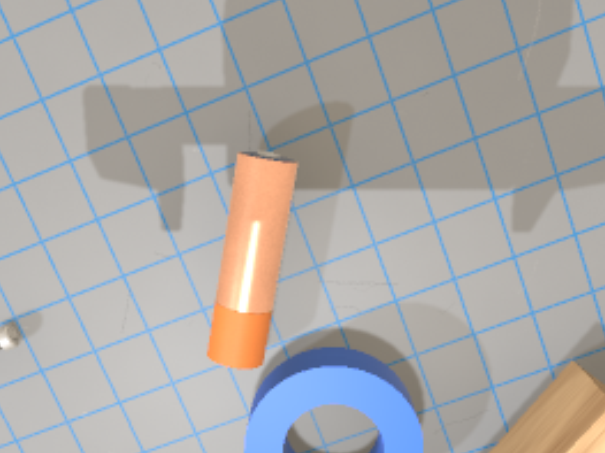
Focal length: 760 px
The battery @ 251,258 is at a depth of 227 mm.
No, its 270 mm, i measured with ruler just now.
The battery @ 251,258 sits 270 mm from the camera.
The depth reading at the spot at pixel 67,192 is 289 mm.
